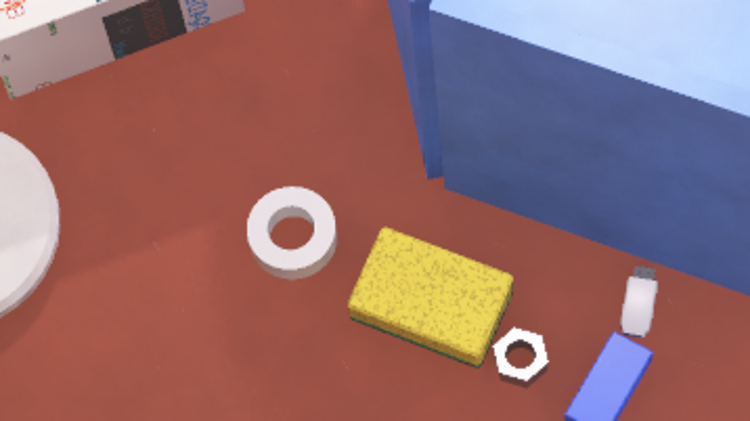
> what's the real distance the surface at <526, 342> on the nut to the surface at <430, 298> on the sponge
0.07m.
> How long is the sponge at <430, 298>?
0.1m.
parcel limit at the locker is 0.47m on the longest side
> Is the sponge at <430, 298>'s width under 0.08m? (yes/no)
Yes.
